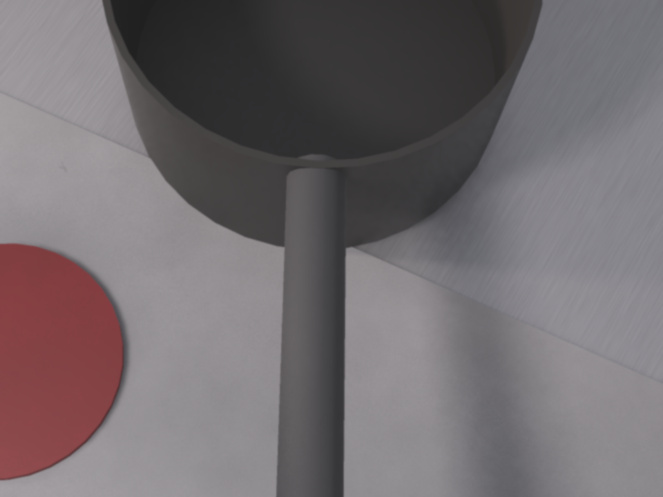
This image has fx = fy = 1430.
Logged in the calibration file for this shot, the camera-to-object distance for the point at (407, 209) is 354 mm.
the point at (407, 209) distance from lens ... 354 mm
